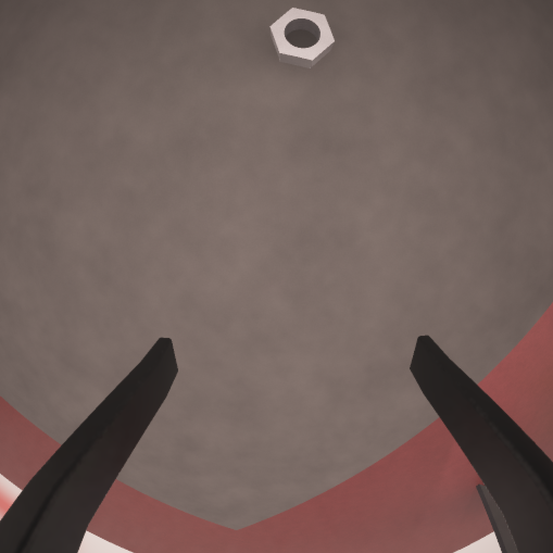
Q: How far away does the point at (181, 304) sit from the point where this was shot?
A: 21.3 cm
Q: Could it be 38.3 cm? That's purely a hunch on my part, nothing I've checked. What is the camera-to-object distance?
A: 21.3 cm
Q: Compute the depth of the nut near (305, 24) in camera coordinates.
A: 13.3 cm
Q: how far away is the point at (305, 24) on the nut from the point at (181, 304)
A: 20.6 cm
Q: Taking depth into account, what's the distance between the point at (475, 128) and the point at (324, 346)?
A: 19.4 cm
